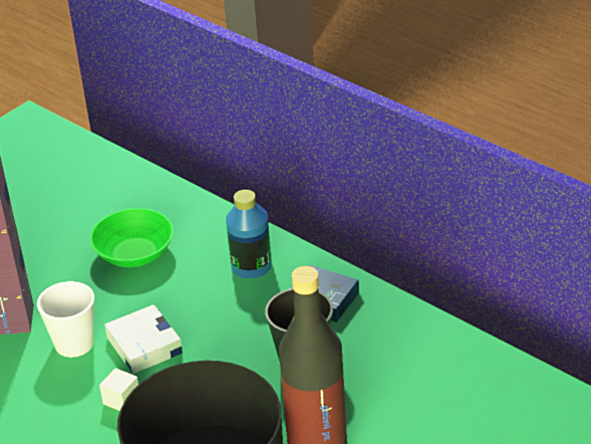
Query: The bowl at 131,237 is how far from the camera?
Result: Maybe 2.36 m.
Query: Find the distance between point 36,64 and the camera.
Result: Point 36,64 sits about 4.06 m away.
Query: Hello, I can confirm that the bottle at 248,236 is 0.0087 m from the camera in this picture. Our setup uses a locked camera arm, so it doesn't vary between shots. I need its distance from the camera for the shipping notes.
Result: About 2.23 m, going by the photo. Is 0.0087 m a typo?
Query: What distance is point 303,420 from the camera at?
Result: 1.91 m or so.
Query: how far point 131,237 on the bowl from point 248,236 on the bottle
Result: That's roughly 0.22 m.
